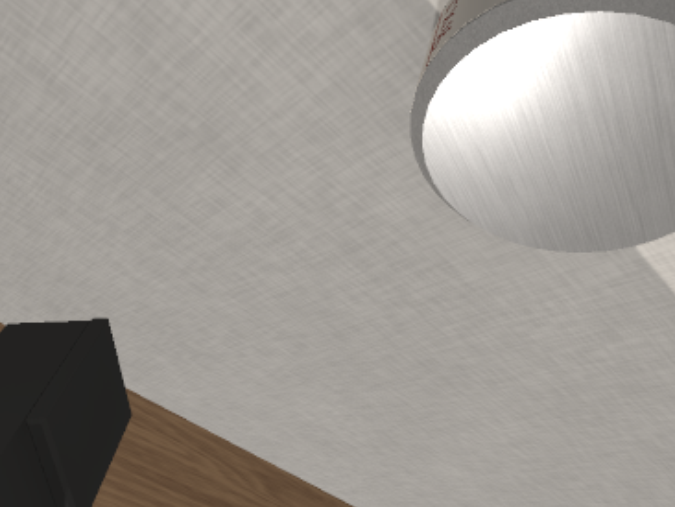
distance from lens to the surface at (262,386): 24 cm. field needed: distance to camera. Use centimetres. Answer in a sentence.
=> The depth is 24 centimetres.
